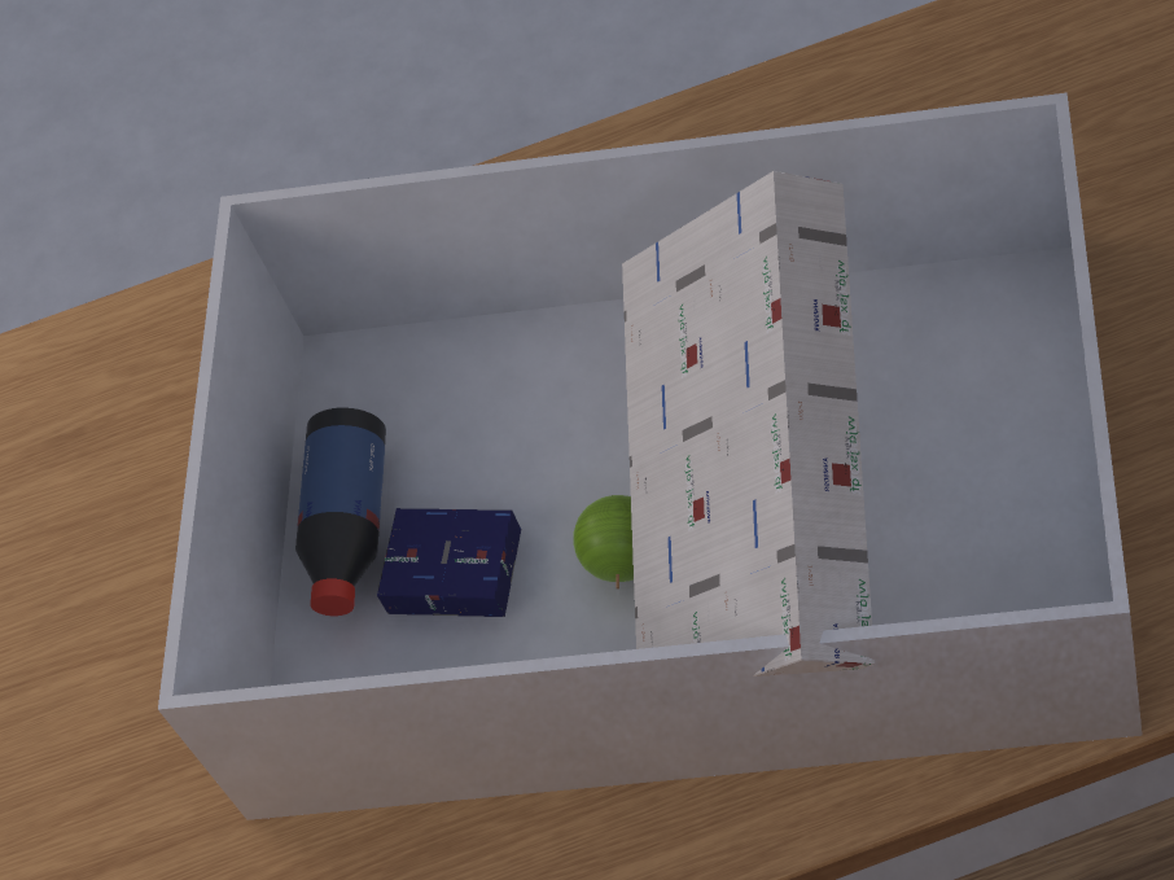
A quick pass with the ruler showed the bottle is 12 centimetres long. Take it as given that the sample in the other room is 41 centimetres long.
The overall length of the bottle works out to 12 centimetres.
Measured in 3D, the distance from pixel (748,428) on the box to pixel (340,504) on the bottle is 27 centimetres.
